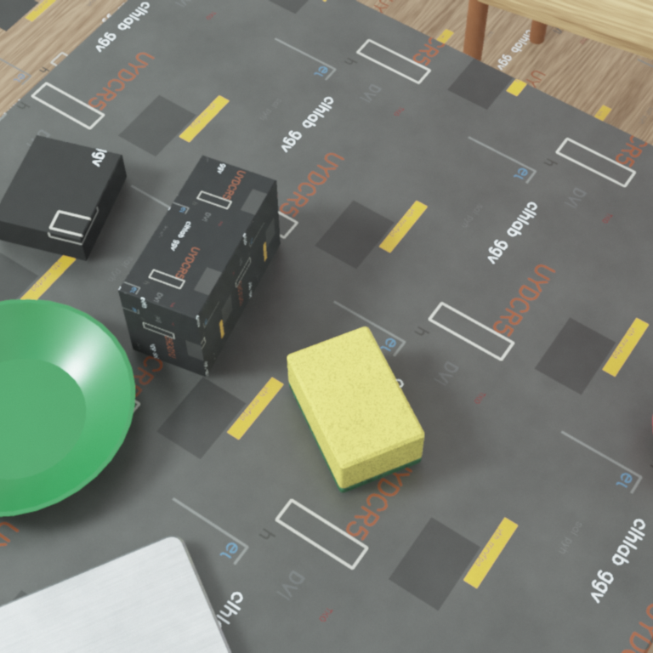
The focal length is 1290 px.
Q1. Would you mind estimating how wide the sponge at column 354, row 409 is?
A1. 0.064 metres, roughly.

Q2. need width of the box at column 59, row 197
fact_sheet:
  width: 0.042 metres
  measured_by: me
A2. You said it's 0.042 metres.

